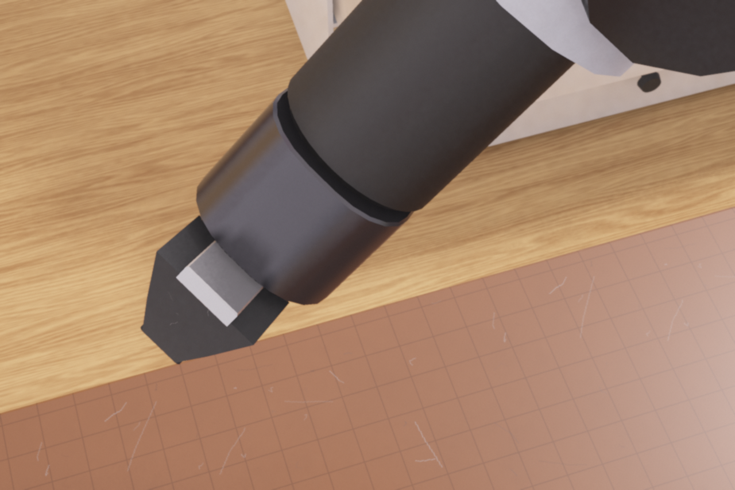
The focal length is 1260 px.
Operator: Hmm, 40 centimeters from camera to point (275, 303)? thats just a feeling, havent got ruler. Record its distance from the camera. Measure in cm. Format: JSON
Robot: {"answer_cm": 39.1}
